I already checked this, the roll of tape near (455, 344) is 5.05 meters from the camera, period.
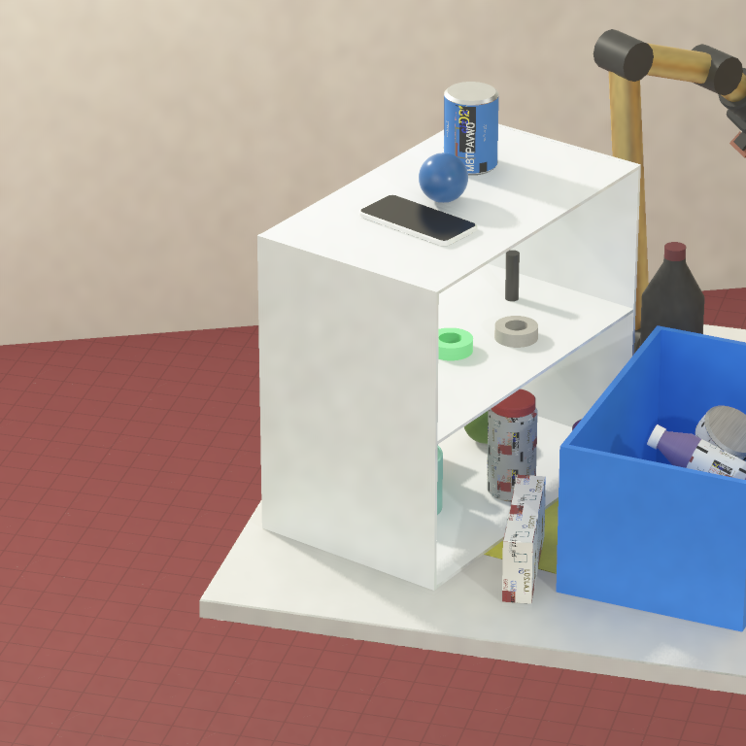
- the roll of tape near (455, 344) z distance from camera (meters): 5.05
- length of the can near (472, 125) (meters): 0.13
